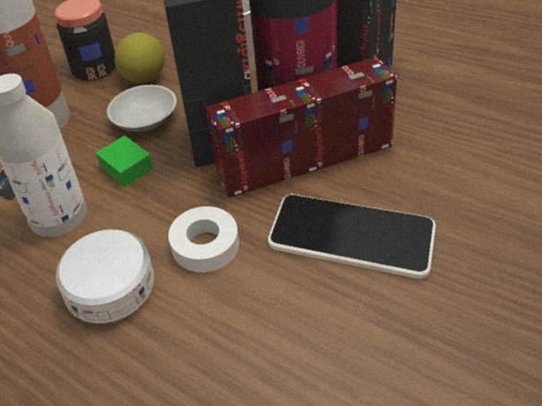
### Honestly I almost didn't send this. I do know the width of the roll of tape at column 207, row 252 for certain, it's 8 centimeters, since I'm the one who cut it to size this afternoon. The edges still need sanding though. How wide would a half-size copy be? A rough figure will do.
That comes to 4 centimeters.

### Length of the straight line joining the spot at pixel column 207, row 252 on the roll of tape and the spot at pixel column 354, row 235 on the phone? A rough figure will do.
17 centimeters

